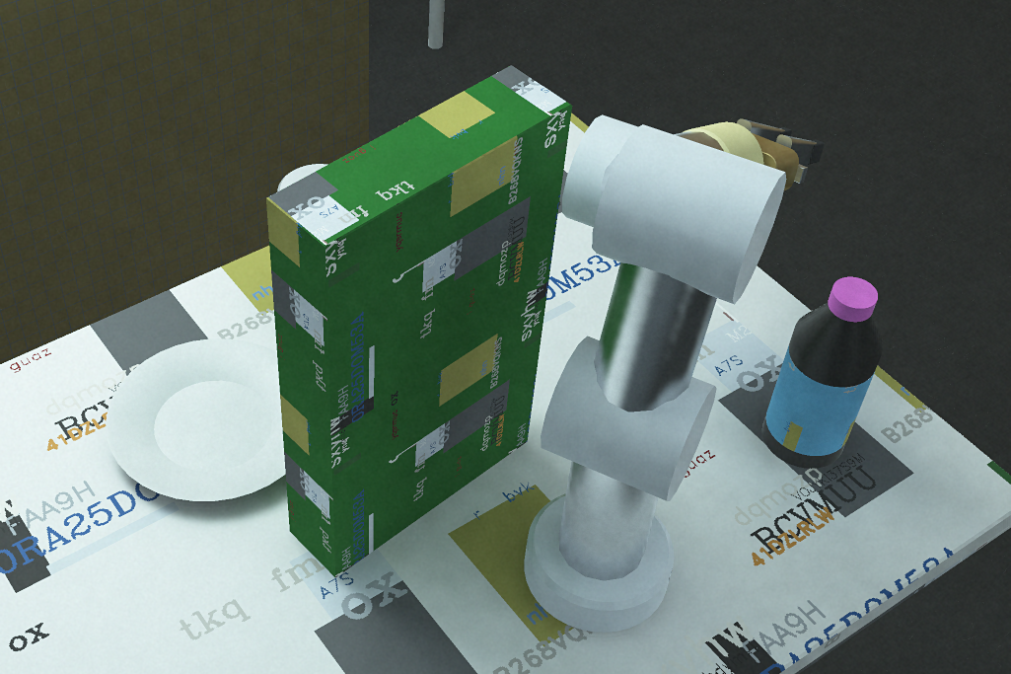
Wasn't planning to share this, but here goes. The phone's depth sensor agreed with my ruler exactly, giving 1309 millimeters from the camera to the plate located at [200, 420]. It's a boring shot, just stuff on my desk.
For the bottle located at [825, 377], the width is 73 millimeters.
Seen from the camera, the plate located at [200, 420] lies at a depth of 1309 millimeters.
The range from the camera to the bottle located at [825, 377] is 1195 millimeters.
